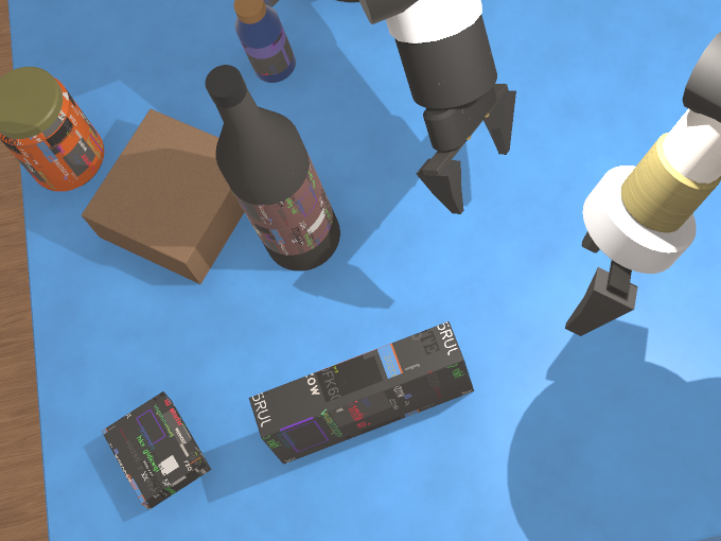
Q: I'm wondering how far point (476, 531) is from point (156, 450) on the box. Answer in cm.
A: Roughly 30.4 centimeters.
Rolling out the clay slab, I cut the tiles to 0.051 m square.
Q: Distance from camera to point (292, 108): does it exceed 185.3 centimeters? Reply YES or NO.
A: NO.
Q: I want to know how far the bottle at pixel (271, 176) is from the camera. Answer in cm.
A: Roughly 117.5 centimeters.
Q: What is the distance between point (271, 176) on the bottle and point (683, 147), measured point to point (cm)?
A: Roughly 39.3 centimeters.
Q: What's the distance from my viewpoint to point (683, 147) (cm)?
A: Roughly 91.2 centimeters.
